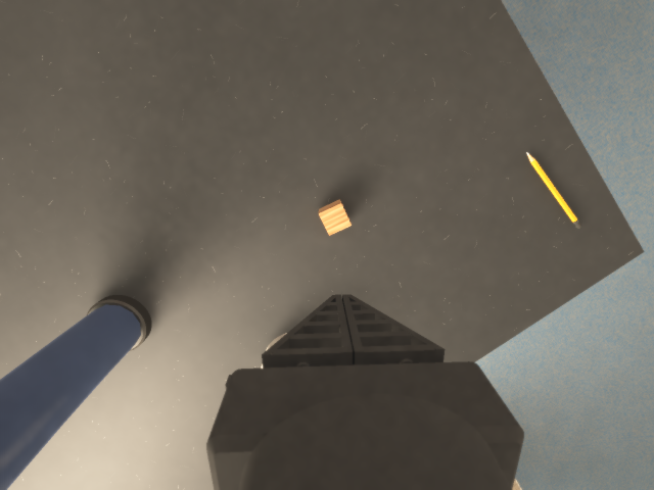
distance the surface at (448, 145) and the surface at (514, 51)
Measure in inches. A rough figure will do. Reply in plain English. About 5in.
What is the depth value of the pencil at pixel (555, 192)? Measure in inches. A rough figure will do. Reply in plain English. Somewhere near 18in.
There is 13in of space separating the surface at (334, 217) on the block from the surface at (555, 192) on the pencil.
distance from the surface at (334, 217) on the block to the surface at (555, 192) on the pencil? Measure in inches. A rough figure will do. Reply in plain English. You said it's 13in.
